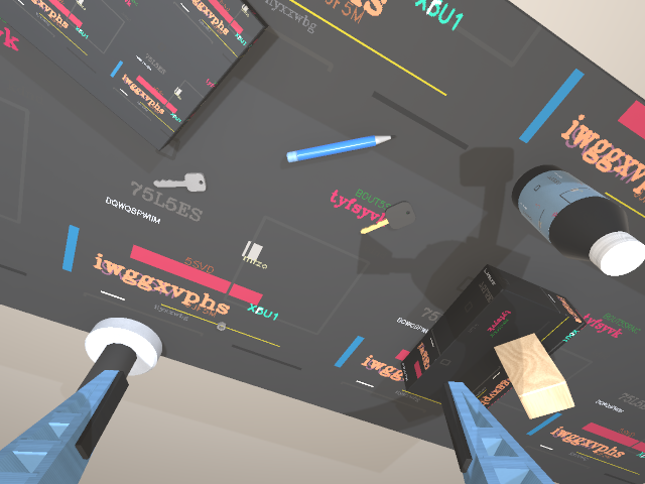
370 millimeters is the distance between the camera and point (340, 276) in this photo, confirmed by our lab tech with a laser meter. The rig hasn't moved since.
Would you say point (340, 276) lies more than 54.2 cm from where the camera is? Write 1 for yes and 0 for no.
0
